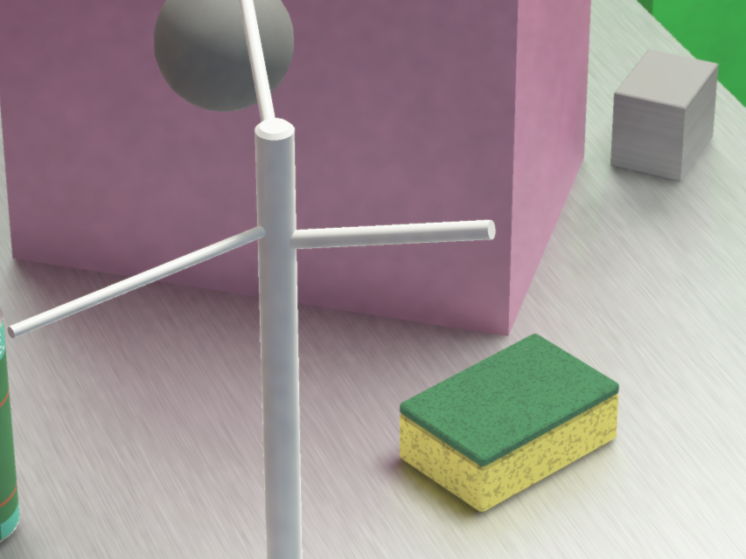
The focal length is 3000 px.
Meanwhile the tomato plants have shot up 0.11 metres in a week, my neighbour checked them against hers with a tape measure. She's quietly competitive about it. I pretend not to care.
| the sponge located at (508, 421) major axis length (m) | 0.1 |
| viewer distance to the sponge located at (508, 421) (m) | 1.6 |
